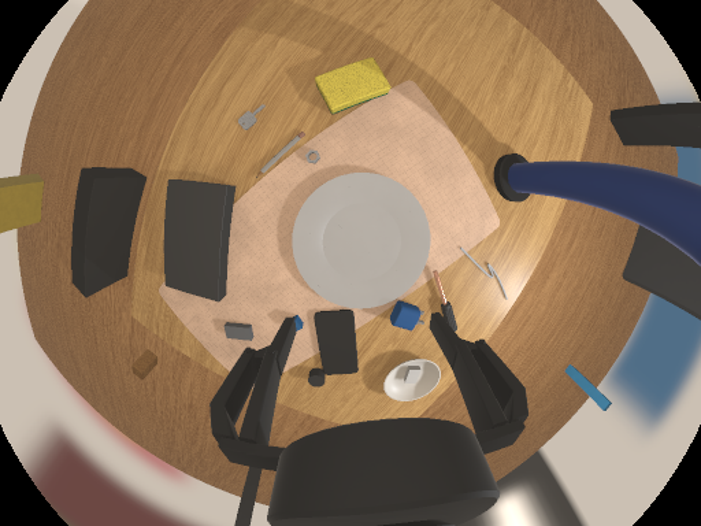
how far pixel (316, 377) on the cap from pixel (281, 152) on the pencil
I'd say 41 centimeters.
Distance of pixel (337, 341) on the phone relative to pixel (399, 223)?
approx 24 centimeters
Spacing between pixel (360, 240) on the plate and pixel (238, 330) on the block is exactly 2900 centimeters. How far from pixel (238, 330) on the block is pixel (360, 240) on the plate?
That 2900 centimeters doesn't fit this picture. I'd estimate 28 centimeters.
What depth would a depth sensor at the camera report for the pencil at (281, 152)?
Estimated at 33 centimeters.
